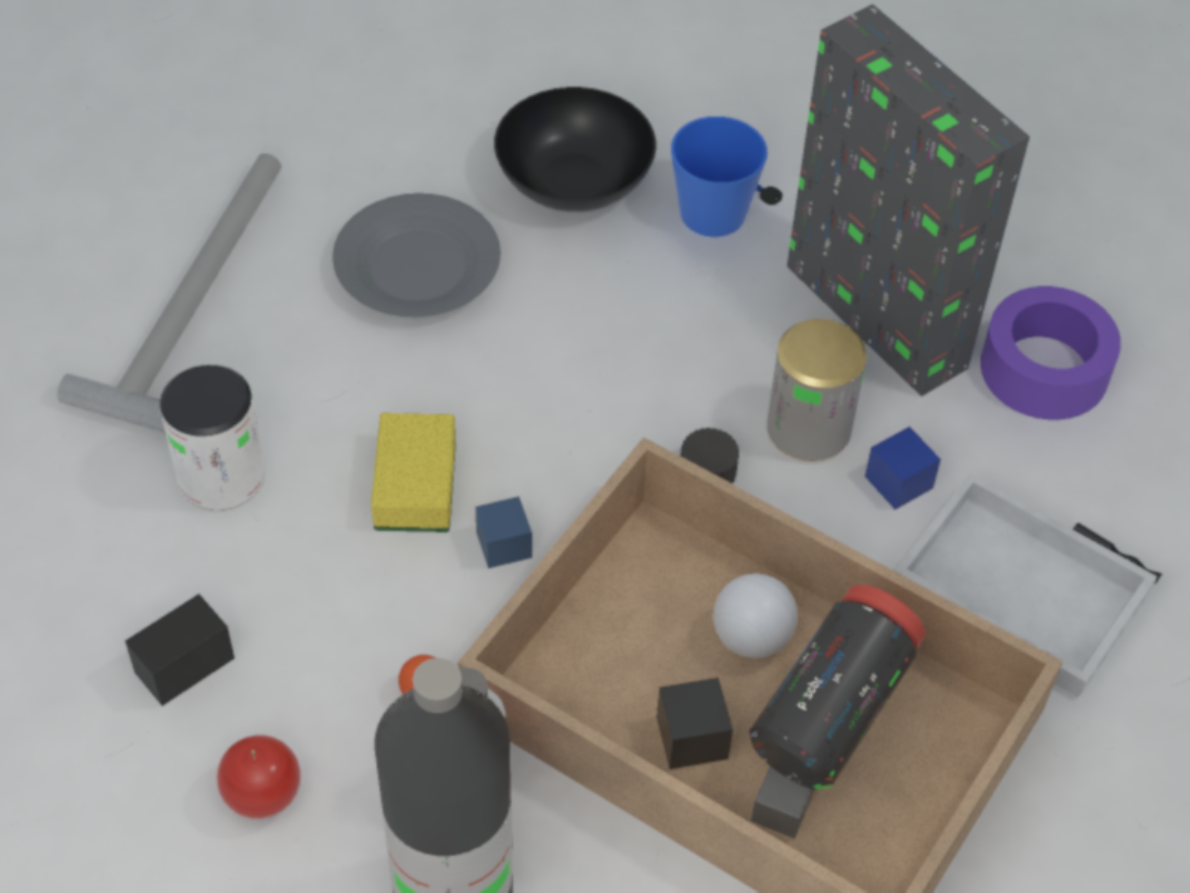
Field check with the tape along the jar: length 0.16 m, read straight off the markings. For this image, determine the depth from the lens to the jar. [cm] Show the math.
Actual size ≈ 16.0 cm (from the question)
Edge pixels: (780, 773), (896, 599)
Size in pixels = √((896 − 780)² + (773 − 599)²) = 209 px
Focal length ≈ 2040 px
Distance from the camera = focal length × actual size ÷ size in pixels = 2040 × 16.0 ÷ 209 = 156.2 cm
